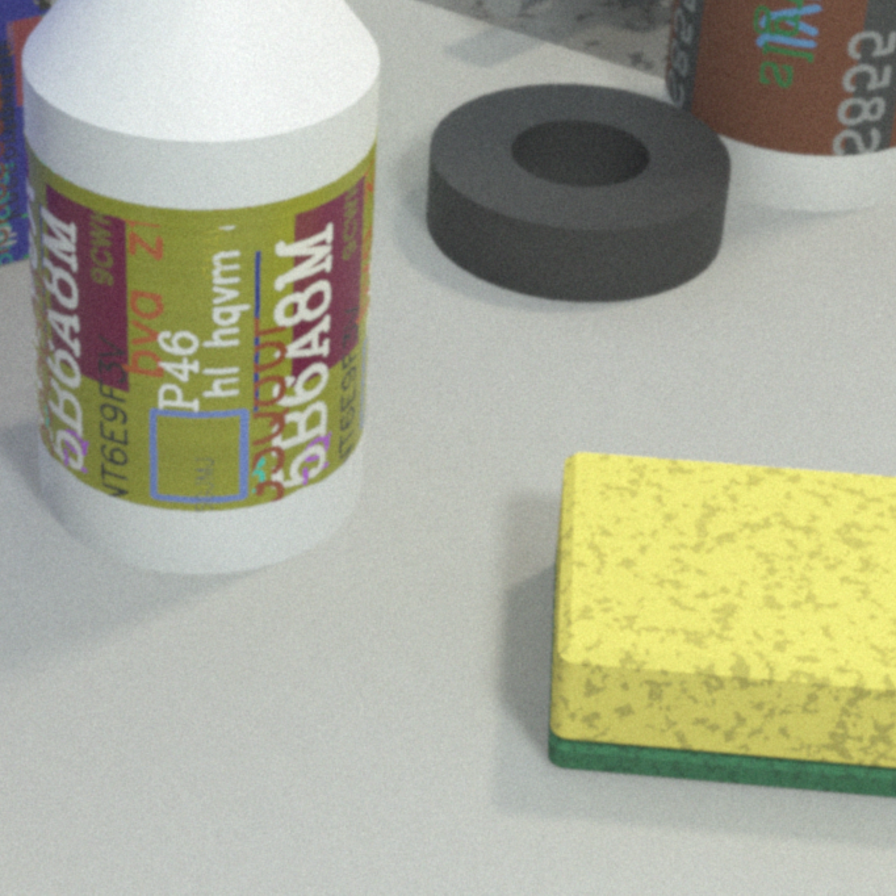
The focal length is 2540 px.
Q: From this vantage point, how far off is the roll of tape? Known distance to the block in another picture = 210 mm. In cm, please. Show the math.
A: True size ≈ 6.7 cm
Edges: (428, 180), (725, 205)
Size in pixels = √((725 − 428)² + (205 − 180)²) = 298 px
Depth = focal length × true size ÷ size in pixels = 2540 × 6.7 ÷ 298 = 57.1 cm
